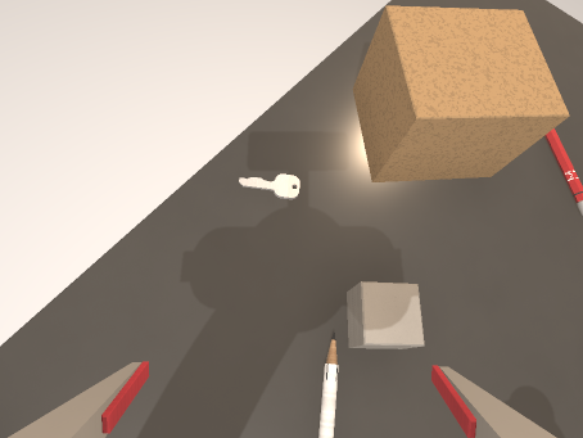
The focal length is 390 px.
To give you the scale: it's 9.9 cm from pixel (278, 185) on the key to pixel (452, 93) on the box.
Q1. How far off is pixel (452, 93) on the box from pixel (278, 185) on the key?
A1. 9.9 cm, as you mentioned.

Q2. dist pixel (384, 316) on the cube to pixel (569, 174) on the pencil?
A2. Straight line: 16.6 cm.

